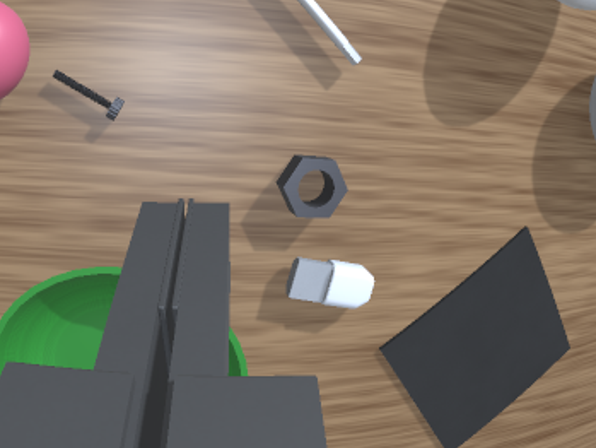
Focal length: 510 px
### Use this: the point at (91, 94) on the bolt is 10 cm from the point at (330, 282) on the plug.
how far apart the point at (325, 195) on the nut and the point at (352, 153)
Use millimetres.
Straight line: 19 mm.

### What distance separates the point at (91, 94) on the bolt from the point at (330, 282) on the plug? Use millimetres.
It's 100 mm.

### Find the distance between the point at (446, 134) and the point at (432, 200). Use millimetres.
Straight line: 26 mm.

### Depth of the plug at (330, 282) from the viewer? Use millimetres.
That's 174 mm.

